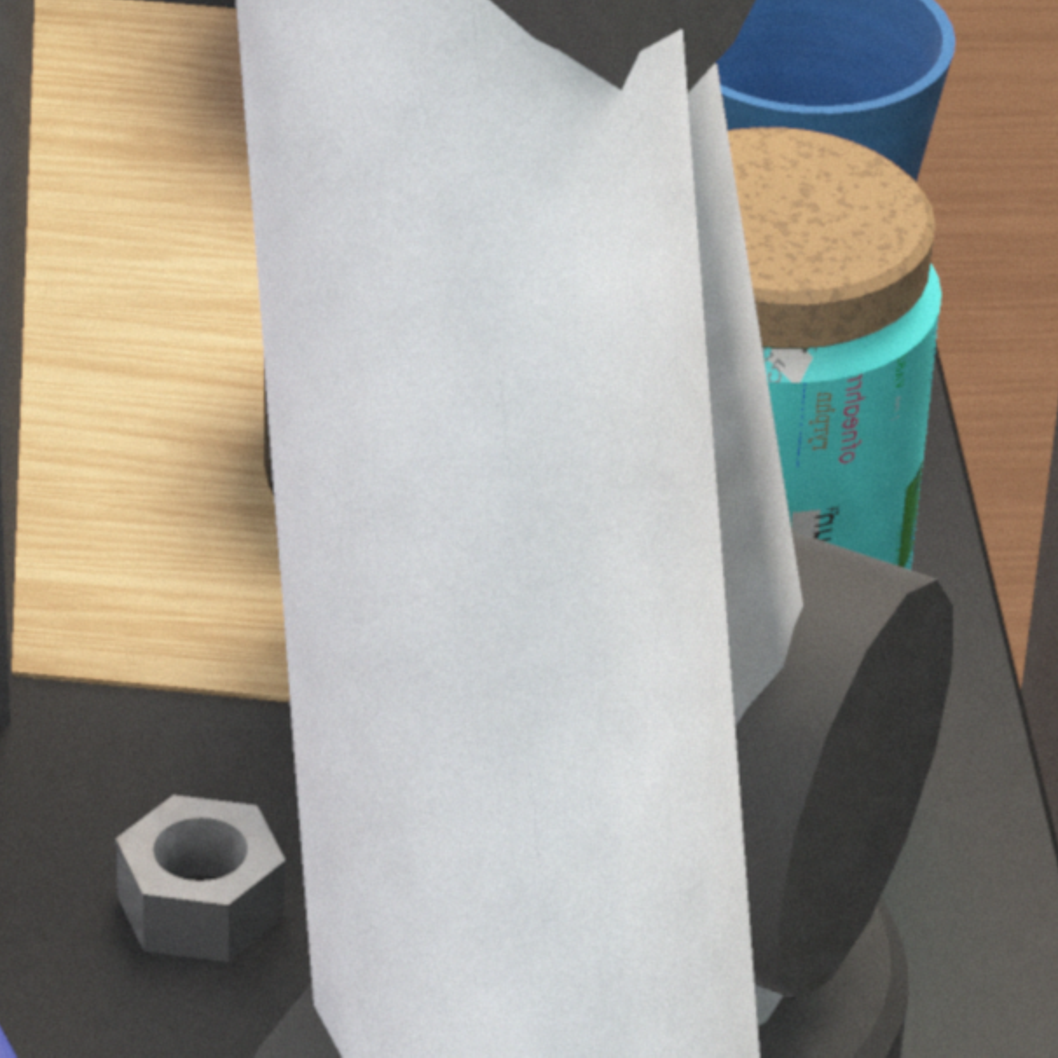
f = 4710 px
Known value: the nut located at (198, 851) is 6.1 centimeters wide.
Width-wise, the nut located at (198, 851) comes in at 6.1 centimeters.
